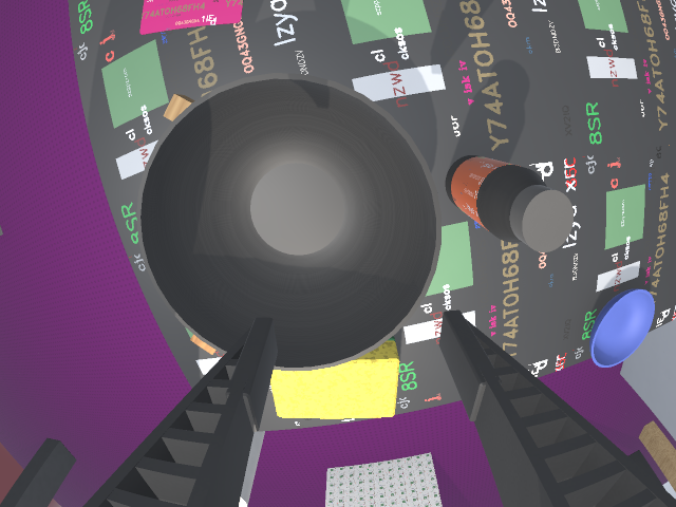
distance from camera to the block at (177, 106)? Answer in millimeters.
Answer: 202
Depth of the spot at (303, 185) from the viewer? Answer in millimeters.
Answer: 235
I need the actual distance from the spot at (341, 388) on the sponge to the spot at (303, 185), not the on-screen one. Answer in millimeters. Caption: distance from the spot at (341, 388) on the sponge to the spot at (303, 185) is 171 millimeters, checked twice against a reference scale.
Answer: 171
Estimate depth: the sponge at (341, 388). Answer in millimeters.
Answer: 277
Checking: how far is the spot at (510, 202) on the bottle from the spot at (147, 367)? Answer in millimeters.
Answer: 1844
